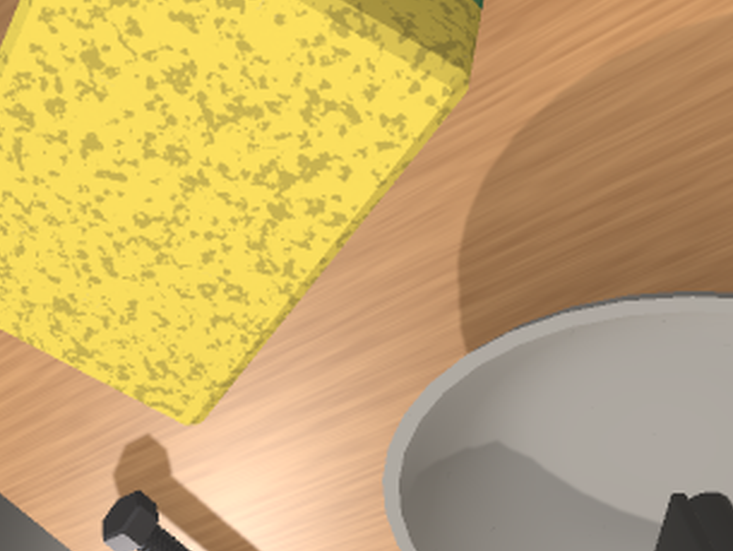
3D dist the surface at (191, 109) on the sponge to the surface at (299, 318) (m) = 0.072
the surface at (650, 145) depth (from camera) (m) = 0.199
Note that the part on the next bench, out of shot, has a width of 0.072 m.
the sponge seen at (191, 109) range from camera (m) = 0.173
